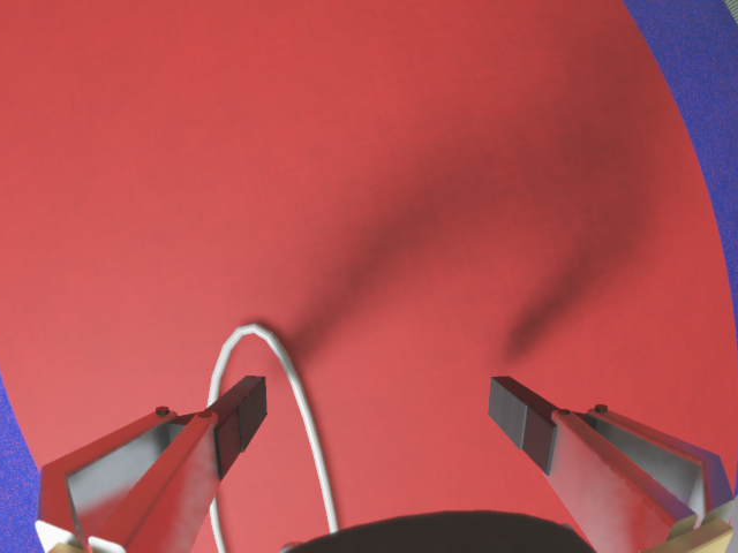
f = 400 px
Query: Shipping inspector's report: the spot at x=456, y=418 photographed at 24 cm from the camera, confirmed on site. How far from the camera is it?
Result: 24 cm
